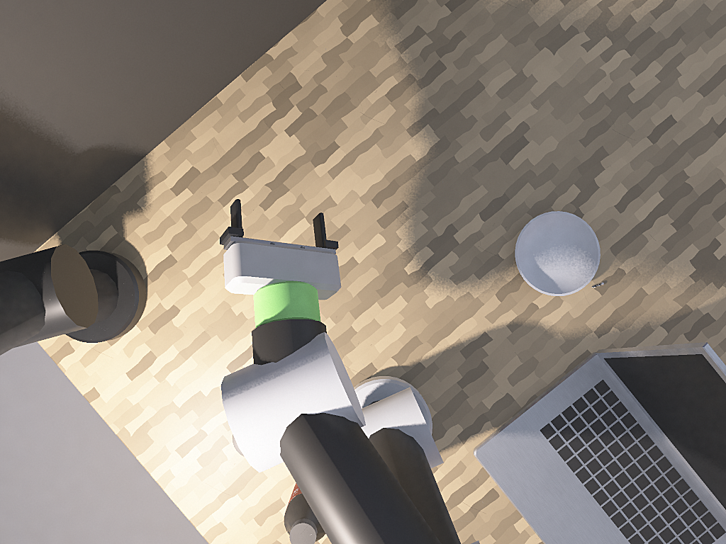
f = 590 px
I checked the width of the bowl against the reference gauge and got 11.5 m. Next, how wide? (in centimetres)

11.5 m can't be right. It looks like about 11.5 cm.

